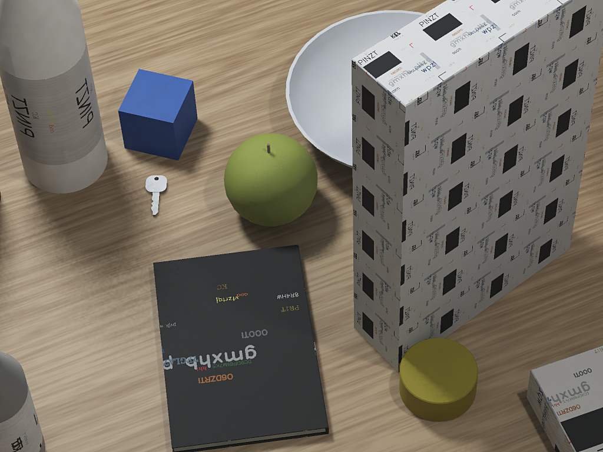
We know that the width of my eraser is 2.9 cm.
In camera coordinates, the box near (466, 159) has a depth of 123.5 cm.
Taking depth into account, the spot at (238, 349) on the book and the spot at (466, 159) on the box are 27.9 cm apart.
